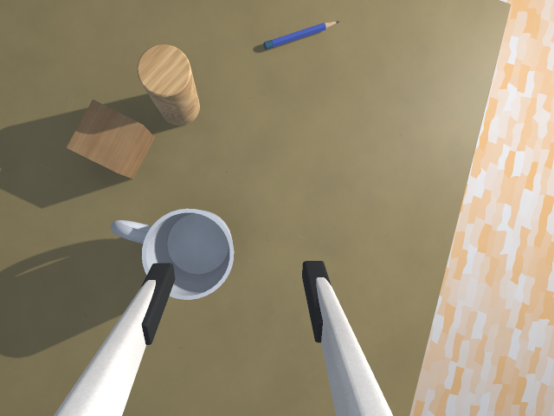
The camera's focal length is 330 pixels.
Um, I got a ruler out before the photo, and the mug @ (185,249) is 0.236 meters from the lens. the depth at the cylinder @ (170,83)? The camera is 0.179 meters from the cylinder @ (170,83).
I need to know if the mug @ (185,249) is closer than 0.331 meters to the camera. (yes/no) yes
